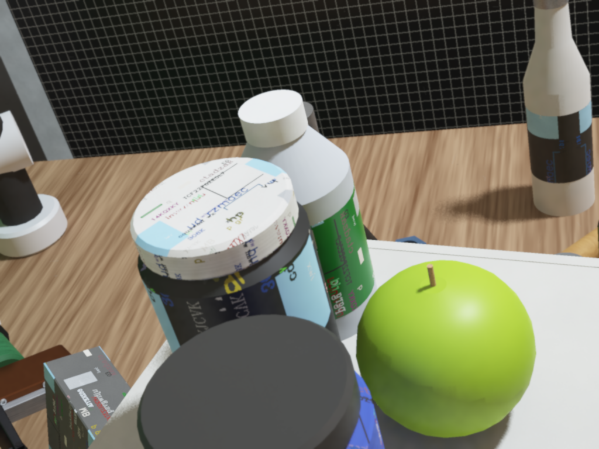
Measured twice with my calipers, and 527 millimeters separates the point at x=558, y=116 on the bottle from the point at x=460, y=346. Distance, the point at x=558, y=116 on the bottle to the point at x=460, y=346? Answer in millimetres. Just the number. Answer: 527
